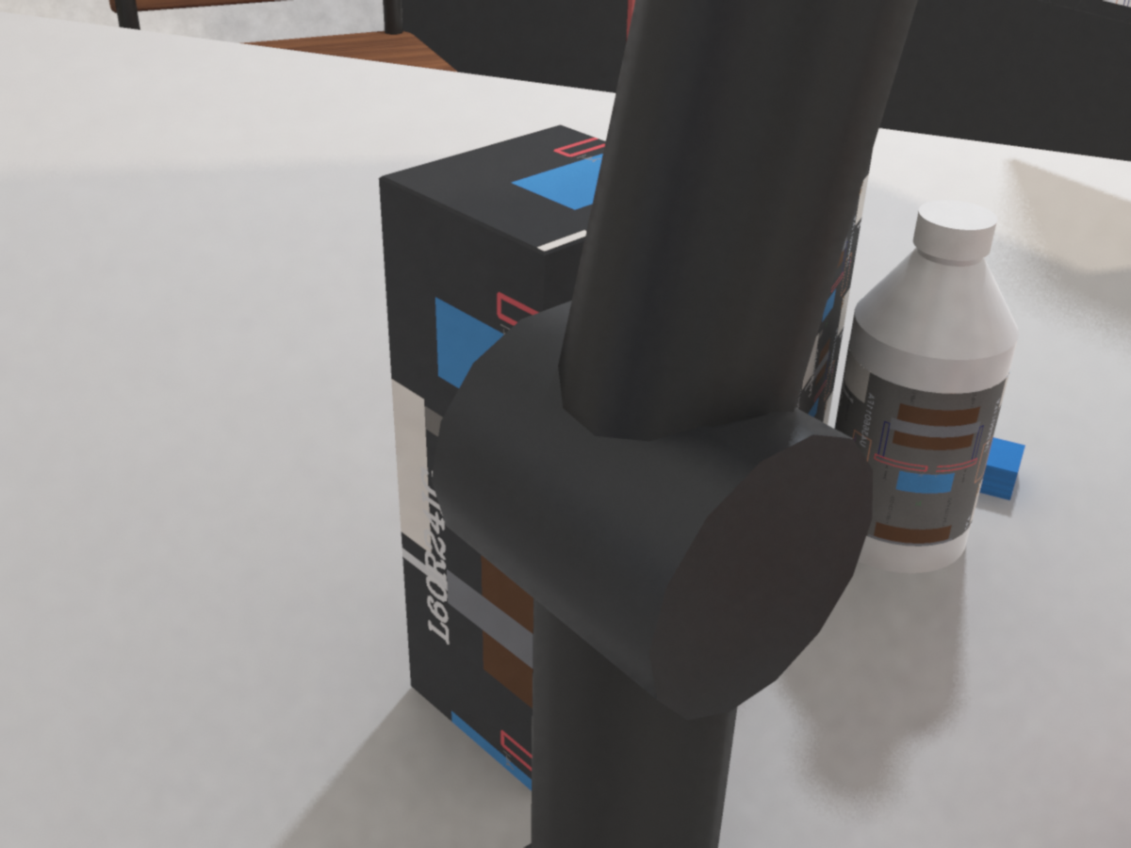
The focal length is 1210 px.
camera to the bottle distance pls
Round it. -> 19 in
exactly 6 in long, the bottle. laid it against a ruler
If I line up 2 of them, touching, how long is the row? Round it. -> 12 in
